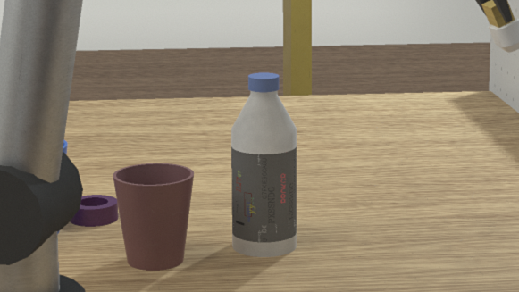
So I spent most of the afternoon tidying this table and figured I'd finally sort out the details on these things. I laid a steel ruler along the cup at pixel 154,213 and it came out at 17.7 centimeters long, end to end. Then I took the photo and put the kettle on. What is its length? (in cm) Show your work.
Physical size = 17.7 cm (from the question)
There's nothing to calculate: the length is 17.7 cm.
